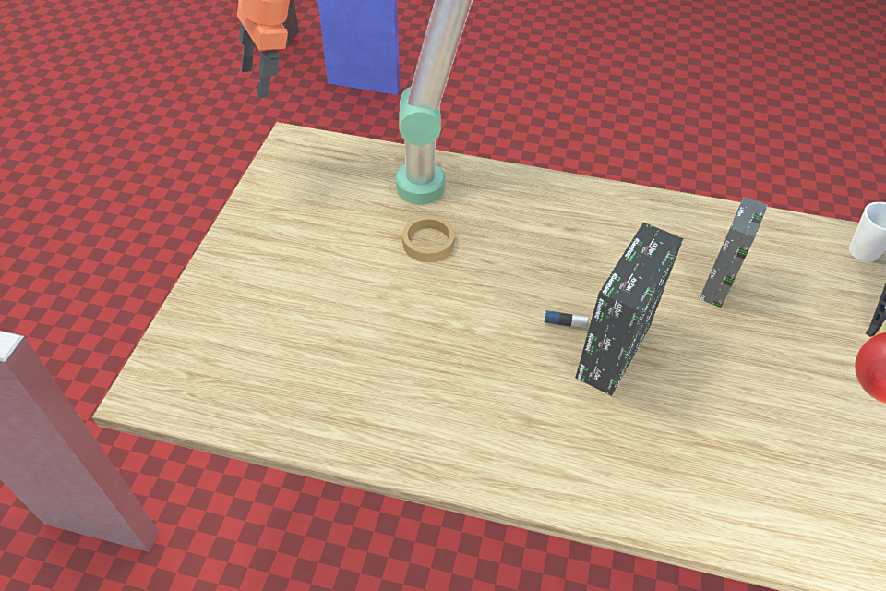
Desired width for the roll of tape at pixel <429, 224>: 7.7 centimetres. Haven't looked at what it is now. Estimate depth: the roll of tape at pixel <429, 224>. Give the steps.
Actual size ≈ 9.8 cm
Endpoints: (402, 239), (453, 239)
Size in the image = 453 - 402 = 51 px
Focal length ≈ 750 px
Distance from the camera = focal length * actual size / size in the image = 750 * 9.8 / 51 = 144.1 cm
